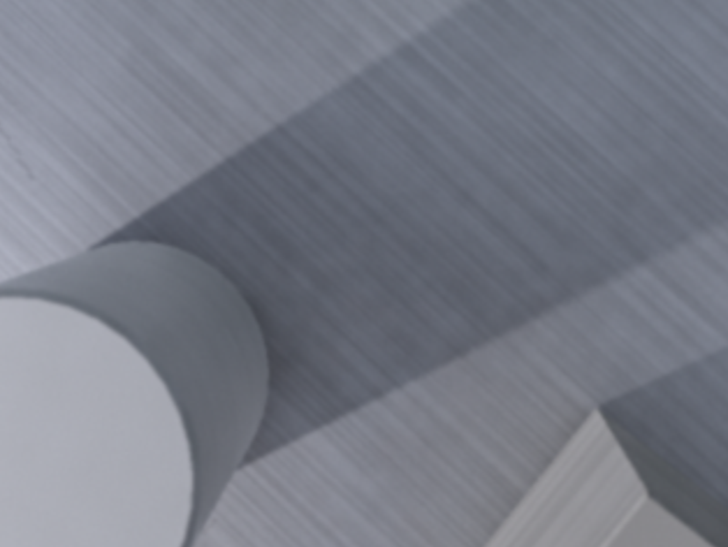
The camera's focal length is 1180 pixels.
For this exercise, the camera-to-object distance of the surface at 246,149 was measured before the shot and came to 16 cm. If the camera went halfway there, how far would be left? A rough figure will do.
8 cm
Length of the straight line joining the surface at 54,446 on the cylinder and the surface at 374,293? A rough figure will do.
6 cm
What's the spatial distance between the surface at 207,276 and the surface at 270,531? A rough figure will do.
4 cm
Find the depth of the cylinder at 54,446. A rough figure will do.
11 cm
